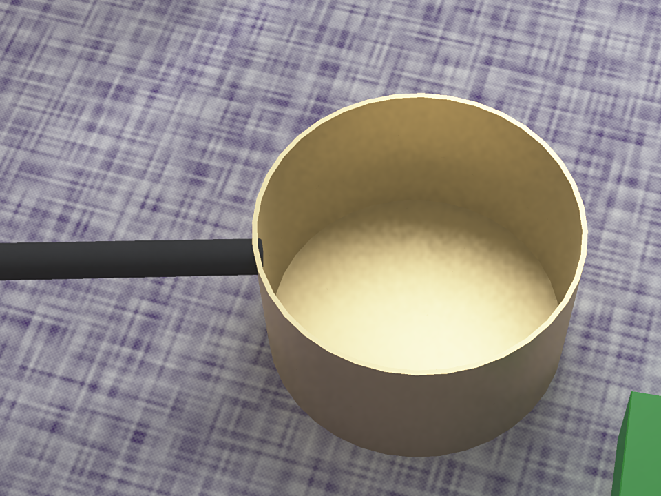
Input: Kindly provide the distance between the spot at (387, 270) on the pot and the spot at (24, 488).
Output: 274 millimeters
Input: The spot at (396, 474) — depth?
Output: 1022 millimeters
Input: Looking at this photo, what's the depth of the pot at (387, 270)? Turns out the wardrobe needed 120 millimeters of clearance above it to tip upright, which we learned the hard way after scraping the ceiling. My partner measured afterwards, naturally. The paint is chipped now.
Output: 1097 millimeters
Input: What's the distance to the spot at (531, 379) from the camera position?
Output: 993 millimeters
